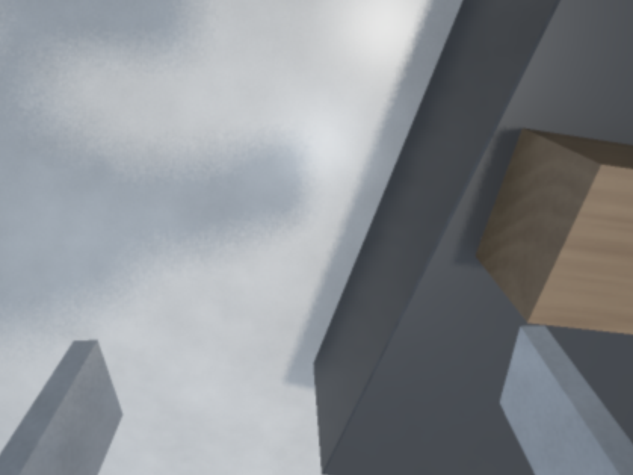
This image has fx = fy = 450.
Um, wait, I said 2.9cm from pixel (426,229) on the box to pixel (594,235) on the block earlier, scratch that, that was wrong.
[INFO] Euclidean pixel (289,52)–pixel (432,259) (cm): 10.9
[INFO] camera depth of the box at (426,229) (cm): 16.3
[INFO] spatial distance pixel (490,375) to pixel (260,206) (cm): 12.9
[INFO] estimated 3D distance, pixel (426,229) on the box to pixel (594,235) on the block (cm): 6
